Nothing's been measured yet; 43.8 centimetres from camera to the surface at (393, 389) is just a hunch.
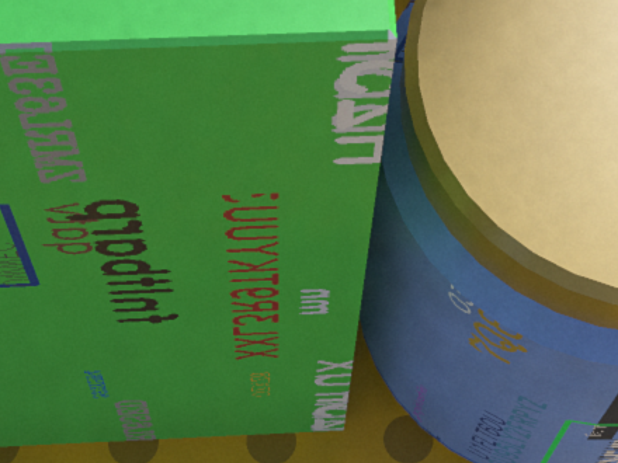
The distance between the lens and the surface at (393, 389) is 35.2 centimetres.
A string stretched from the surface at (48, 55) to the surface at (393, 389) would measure 17.3 centimetres.
